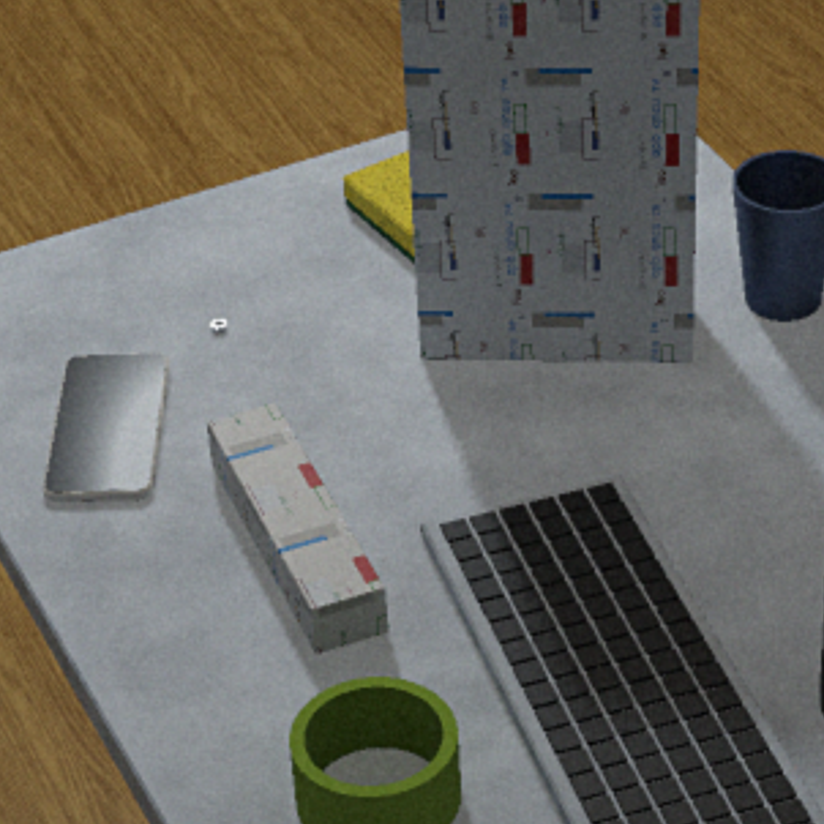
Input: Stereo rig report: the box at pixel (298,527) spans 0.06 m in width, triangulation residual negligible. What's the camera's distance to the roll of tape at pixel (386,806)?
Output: Seen from the camera, the roll of tape at pixel (386,806) lies at a depth of 1.77 m.
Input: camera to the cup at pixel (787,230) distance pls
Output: The distance between the lens and the cup at pixel (787,230) is 2.13 m.
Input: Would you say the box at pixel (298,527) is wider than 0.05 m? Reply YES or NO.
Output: YES
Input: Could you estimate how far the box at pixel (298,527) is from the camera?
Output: The depth of the box at pixel (298,527) is 1.98 m.
